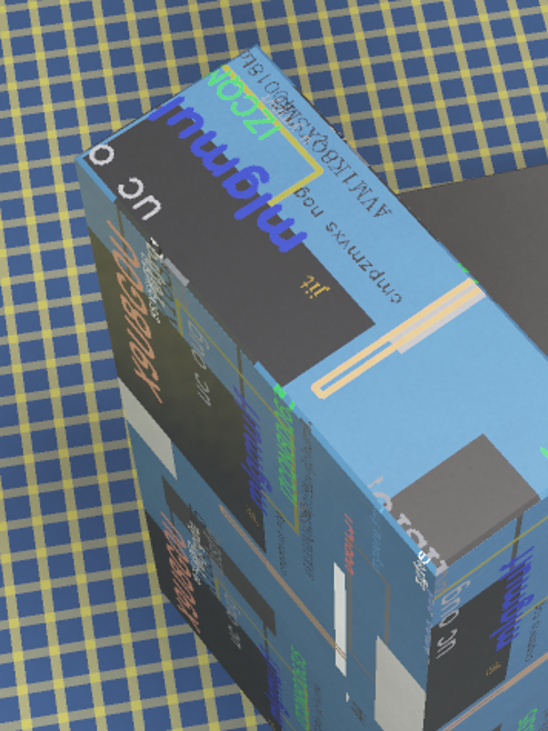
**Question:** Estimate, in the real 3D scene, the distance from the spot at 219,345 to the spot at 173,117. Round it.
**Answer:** around 4 cm

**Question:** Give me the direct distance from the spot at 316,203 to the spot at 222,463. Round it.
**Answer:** around 6 cm

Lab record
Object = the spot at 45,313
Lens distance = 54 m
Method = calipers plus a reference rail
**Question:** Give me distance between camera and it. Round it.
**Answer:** 54 m can't be right. It looks like about 54 cm.

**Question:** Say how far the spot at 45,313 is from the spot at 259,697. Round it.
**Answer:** around 12 cm

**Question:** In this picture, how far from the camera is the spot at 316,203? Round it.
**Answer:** around 35 cm

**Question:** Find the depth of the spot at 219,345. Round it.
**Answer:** around 35 cm

